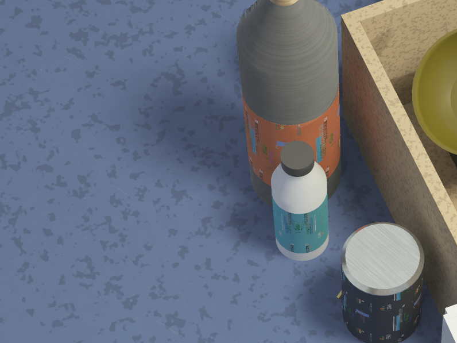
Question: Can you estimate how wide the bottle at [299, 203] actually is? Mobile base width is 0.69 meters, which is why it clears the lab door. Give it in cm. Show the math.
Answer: Distance ≈ 182.3 cm
Opposite edges: (273, 202), (327, 199)
Size in the image = √((327 - 273)² + (202 - 199)²) = 54 px
Focal length ≈ 2010 px
Real size = distance · size in the image / focal length = 182.3 · 54 / 2010 = 4.9 cm
